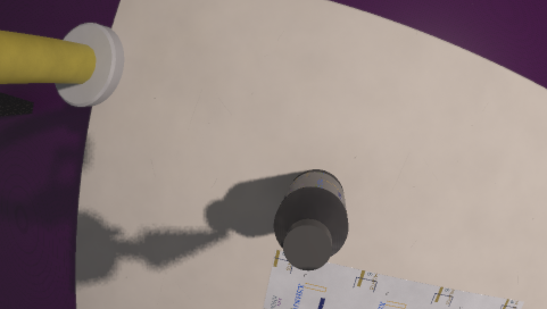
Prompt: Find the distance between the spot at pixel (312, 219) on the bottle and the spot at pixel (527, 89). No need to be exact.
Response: 10 in

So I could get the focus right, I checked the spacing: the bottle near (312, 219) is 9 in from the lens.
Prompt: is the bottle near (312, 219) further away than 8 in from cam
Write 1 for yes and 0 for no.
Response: 1

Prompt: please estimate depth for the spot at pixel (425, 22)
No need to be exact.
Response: 45 in

